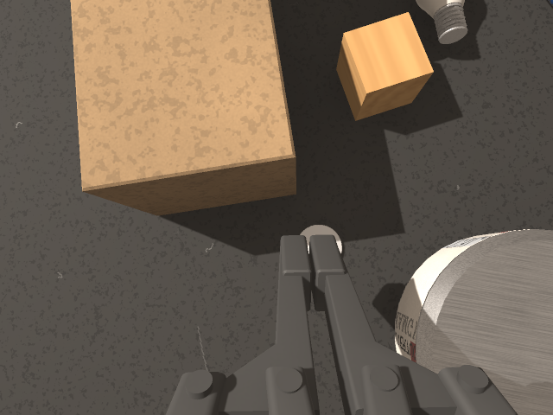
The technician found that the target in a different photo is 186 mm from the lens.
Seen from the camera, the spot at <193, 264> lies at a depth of 159 mm.
